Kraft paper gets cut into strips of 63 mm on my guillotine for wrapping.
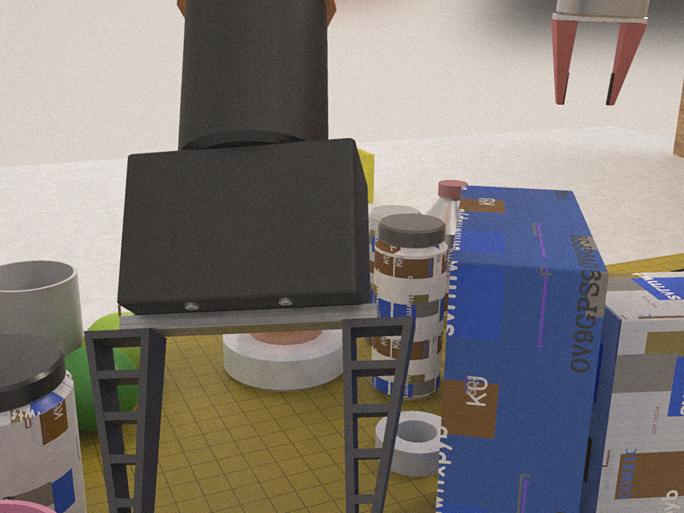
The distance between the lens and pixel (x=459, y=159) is 5104 mm.
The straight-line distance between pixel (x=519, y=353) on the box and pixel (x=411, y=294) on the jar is 289 mm.
